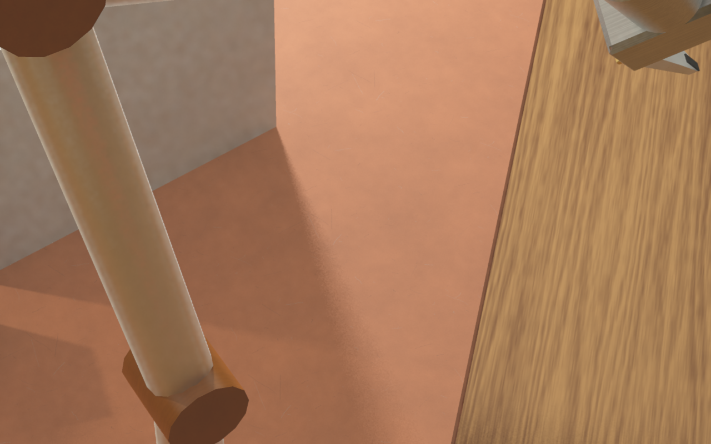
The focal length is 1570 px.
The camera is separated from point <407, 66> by 146.4 cm.
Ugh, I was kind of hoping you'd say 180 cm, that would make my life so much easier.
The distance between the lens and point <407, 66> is 146.4 cm.
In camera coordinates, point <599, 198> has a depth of 235 cm.
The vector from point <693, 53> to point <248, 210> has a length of 142.5 cm.
